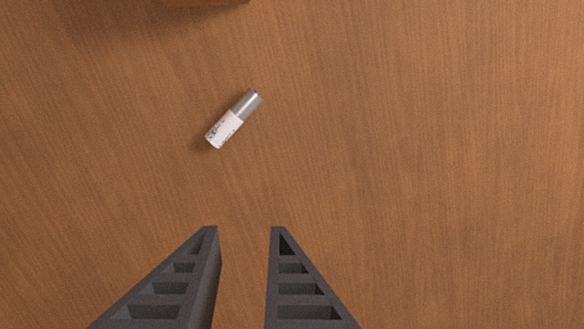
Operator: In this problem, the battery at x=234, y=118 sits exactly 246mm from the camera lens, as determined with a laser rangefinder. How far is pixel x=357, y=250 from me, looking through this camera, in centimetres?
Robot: 32.5 centimetres
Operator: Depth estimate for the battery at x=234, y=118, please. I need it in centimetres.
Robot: 24.6 centimetres
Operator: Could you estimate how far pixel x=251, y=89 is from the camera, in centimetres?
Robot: 24.6 centimetres
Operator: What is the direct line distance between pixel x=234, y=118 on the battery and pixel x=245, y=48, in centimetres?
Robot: 5.1 centimetres
